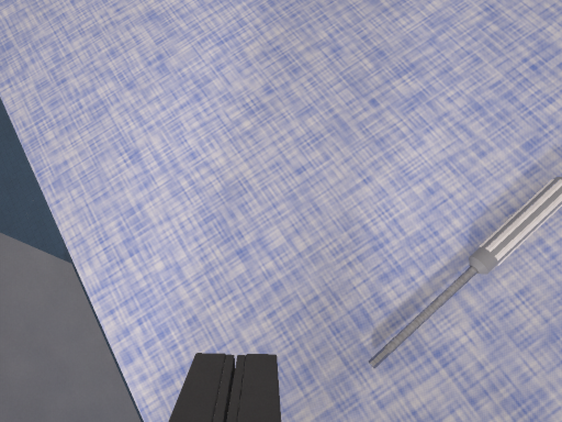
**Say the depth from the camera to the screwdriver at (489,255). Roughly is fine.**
22 cm

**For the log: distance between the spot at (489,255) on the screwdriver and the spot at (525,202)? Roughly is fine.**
4 cm

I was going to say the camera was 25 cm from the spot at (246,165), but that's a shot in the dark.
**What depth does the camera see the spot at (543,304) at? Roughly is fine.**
22 cm

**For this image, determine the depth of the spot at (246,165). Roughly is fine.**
27 cm

